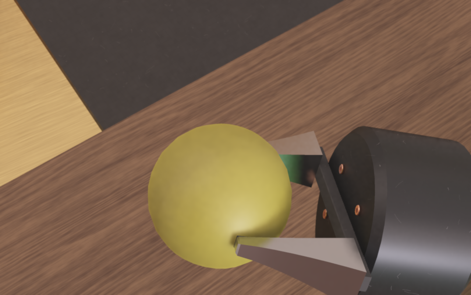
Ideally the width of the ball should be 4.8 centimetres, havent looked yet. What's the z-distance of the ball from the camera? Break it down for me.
Actual span ≈ 6.5 cm
Edge pixels: (165, 243), (272, 147)
Span in pixels = √((272 − 165)² + (243 − 147)²) = 144 px
Focal length ≈ 920 px
Depth = focal length × actual span / span in pixels = 920 × 6.5 / 144 = 41.5 cm
